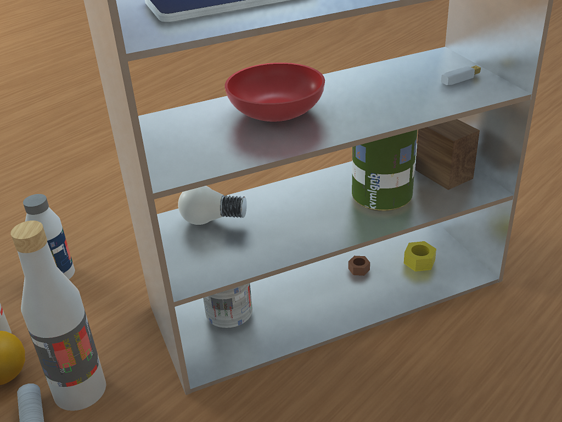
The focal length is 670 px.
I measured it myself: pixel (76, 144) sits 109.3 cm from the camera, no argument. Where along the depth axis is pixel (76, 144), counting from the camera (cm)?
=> The answer is 109.3 cm.
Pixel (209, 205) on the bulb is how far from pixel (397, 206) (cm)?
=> I get 19.1 cm.
